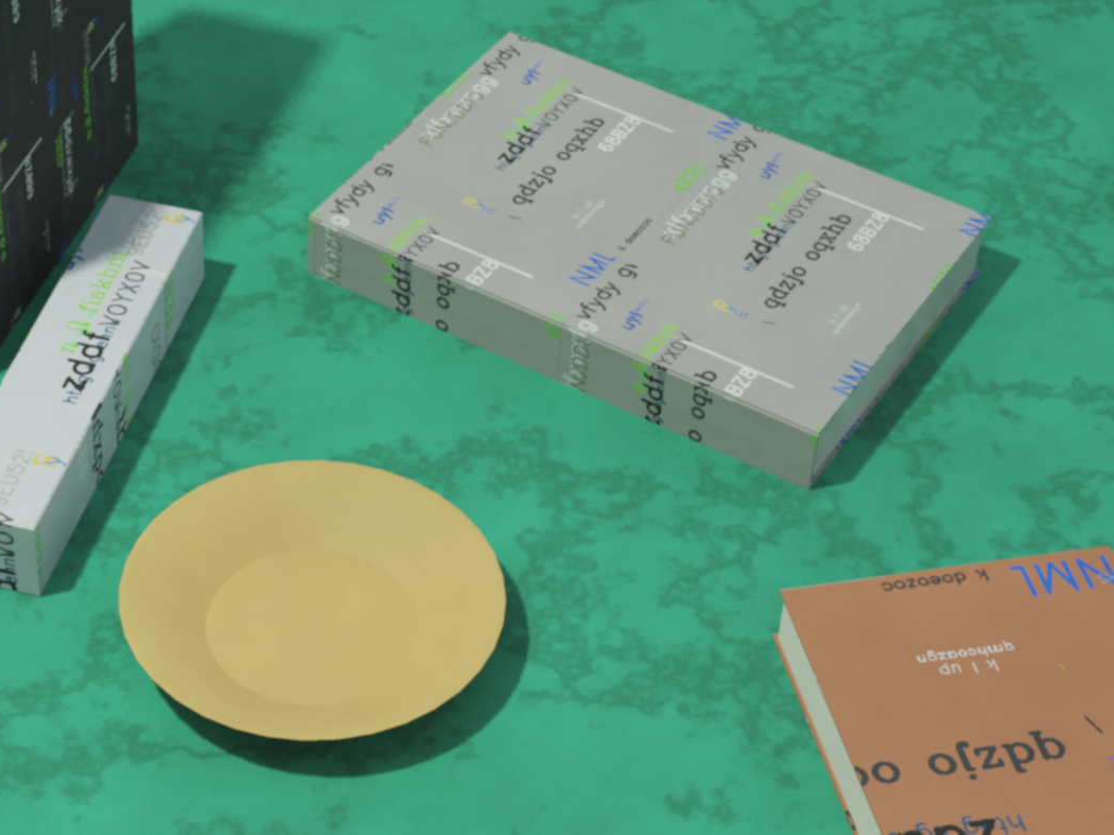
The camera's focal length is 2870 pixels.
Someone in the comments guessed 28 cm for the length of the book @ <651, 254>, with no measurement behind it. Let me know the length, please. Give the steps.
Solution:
Depth ≈ 120.9 cm
Edge pixels: (398, 134), (910, 358)
Apparent span = √((910 − 398)² + (358 − 134)²) = 559 px
True span = depth × apparent span ÷ focal length = 120.9 × 559 ÷ 2870 = 23.5 cm
